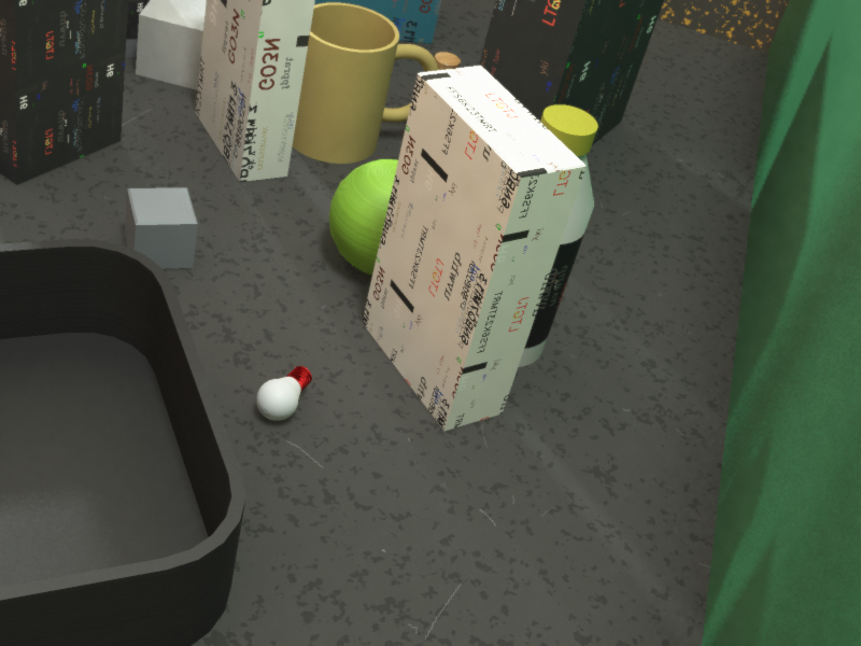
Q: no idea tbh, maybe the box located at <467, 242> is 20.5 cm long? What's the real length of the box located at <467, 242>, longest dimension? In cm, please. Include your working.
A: Depth: about 65.3 cm
Edge pixels: (434, 418), (508, 92)
Size in the image = sqrt((508 - 434)^2 + (418 - 92)^2) = 334 px
Focal length: about 1230 px
Physical size = depth * size in the image / focal length = 65.3 * 334 / 1230 = 17.7 cm
